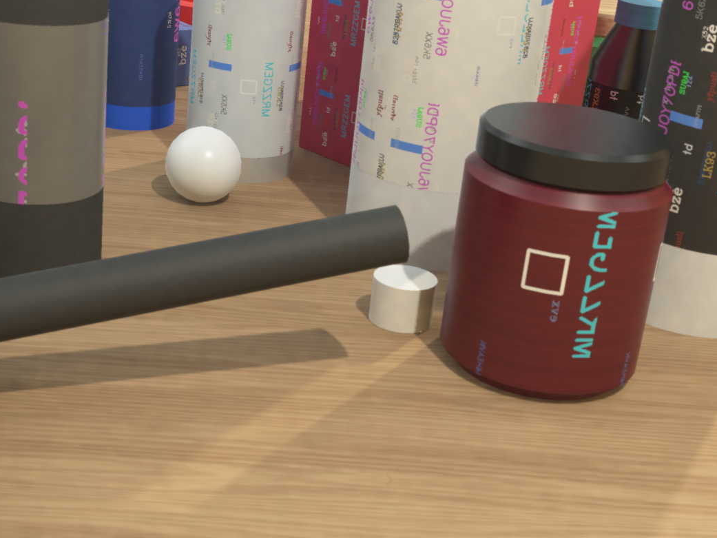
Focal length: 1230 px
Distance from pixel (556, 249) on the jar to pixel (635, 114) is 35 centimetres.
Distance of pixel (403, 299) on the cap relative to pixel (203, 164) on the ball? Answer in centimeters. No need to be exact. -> 20 centimetres.
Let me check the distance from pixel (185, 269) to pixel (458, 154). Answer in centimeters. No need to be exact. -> 25 centimetres.
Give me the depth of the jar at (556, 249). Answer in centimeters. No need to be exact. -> 58 centimetres.
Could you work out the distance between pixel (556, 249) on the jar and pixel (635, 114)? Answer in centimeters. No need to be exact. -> 35 centimetres.
